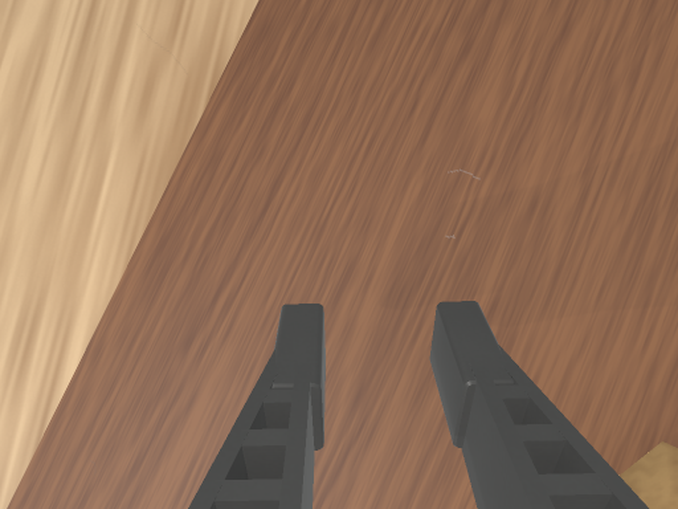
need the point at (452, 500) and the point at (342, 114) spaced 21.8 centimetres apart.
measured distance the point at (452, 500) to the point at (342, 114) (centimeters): 11.4
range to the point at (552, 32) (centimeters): 12.6
